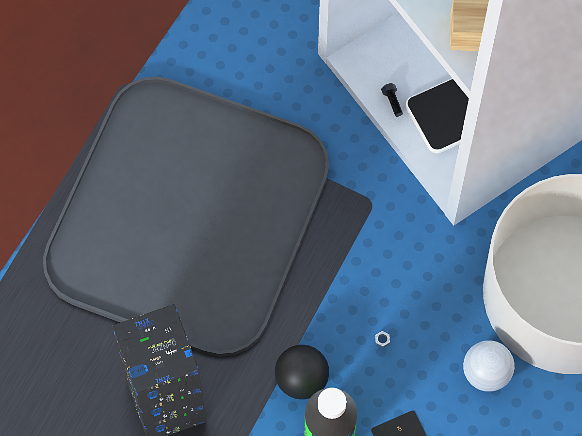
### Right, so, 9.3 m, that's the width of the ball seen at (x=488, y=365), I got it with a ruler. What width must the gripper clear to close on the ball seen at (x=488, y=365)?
I think there's been a mix-up: it looks like 0.06 m, not 9.3 m.

